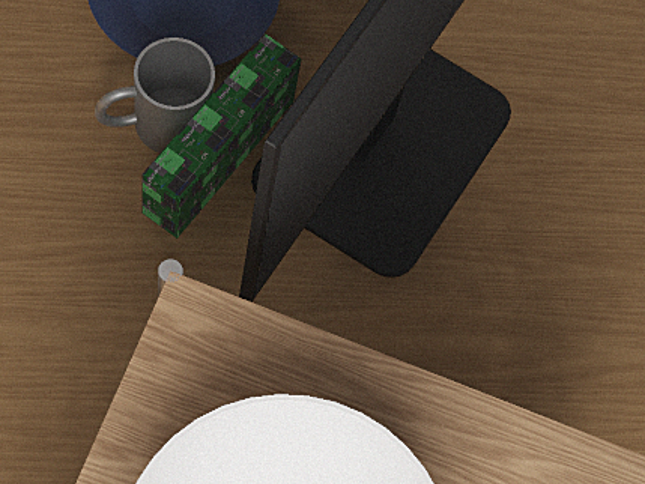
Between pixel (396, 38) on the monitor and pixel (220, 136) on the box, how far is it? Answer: 27.2 cm
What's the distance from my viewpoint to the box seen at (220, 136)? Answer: 140.1 cm
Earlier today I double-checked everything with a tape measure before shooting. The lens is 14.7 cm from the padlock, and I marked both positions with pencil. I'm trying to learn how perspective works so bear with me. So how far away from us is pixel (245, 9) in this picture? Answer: 153.8 cm
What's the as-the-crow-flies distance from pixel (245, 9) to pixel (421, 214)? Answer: 25.9 cm
